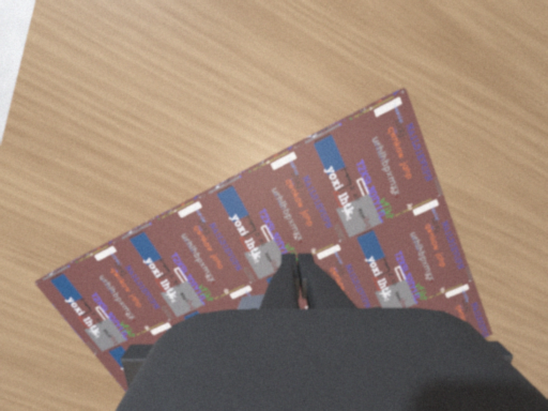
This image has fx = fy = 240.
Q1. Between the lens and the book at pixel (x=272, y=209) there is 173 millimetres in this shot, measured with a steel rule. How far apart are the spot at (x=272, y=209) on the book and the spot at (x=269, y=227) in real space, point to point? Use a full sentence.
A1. A straight line from the spot at (x=272, y=209) on the book to the spot at (x=269, y=227) would be 14 millimetres long.

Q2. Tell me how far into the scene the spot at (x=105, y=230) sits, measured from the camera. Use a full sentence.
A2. The spot at (x=105, y=230) has a depth from the camera of 209 millimetres.

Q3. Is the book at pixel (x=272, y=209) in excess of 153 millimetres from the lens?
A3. yes

